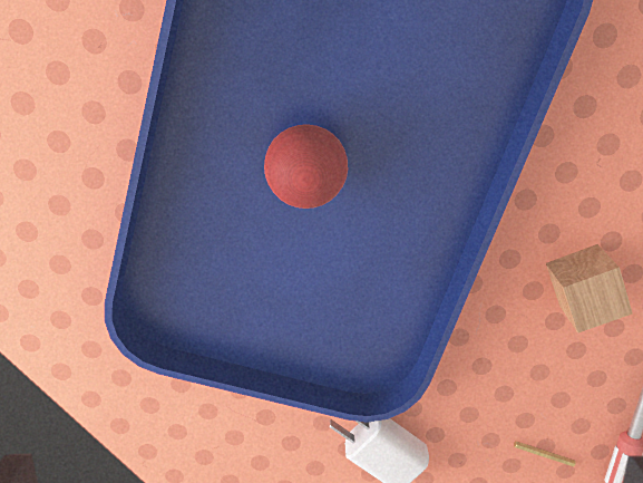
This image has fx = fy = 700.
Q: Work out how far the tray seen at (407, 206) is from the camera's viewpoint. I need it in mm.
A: 361 millimeters
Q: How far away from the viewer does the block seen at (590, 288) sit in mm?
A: 352 millimeters
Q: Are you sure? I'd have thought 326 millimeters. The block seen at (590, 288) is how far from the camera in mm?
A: 352 millimeters
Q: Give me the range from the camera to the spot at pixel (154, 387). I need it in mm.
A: 407 millimeters
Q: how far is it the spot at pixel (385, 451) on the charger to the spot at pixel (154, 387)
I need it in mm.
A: 138 millimeters
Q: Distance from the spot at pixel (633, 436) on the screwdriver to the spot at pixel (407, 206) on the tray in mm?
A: 199 millimeters
